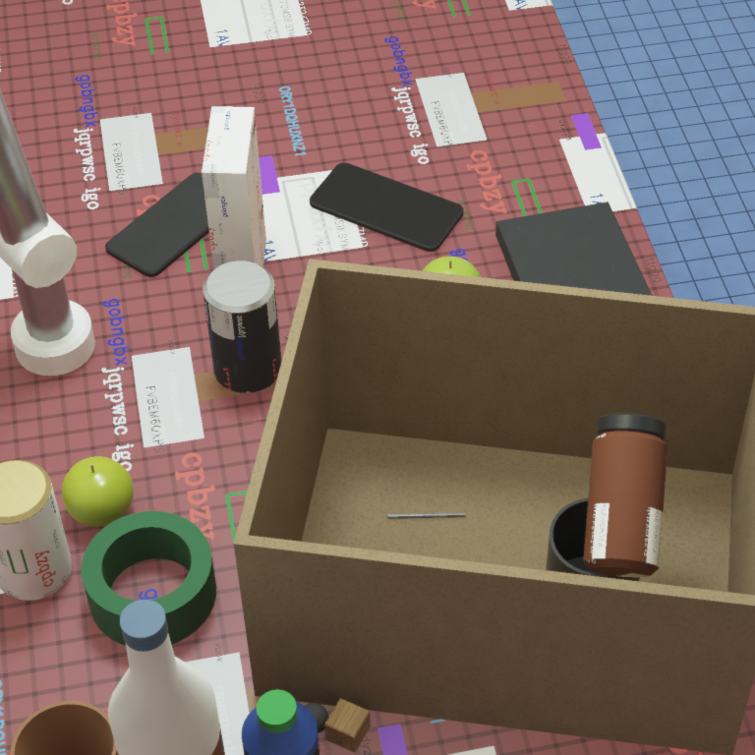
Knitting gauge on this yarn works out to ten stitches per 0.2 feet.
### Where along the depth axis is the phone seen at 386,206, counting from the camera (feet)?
6 feet

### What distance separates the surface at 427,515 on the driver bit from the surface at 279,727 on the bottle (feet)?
1 foot

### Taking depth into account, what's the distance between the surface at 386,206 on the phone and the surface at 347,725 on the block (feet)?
2.1 feet

